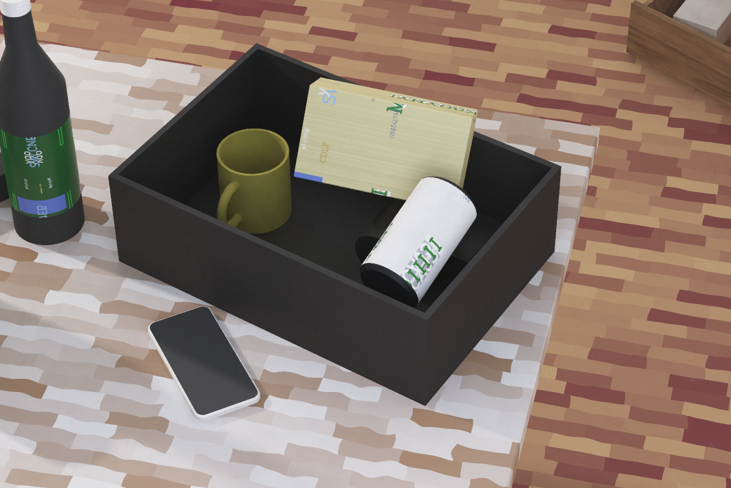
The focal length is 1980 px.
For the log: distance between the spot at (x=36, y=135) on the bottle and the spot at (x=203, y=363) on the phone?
About 0.9 ft.

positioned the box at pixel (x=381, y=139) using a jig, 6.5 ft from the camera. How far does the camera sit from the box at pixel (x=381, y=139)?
6.5 ft.

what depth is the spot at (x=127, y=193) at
About 6.6 ft.

